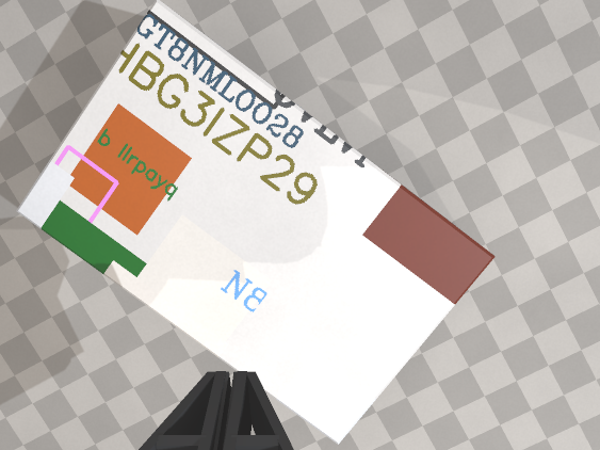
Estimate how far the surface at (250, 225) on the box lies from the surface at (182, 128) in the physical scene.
about 1.2 in
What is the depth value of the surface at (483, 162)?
about 7.1 in
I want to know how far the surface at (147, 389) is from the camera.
about 8 in
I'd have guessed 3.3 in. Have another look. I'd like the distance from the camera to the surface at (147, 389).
about 8 in
